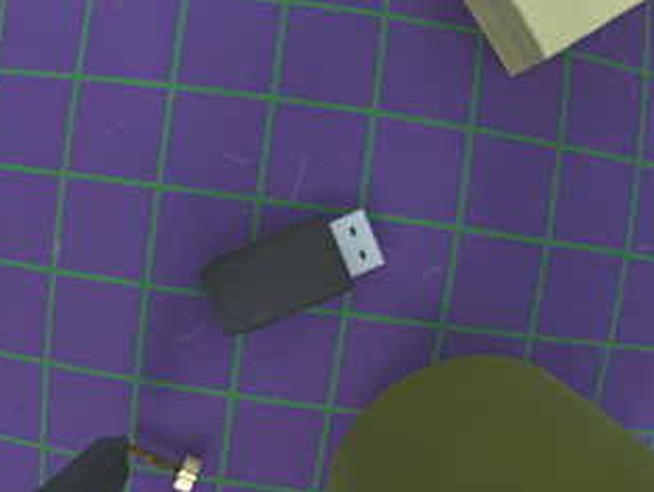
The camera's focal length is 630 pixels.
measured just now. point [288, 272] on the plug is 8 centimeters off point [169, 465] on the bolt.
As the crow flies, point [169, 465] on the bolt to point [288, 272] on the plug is 8 centimeters.
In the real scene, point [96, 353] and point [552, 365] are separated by 16.3 centimeters, point to point.
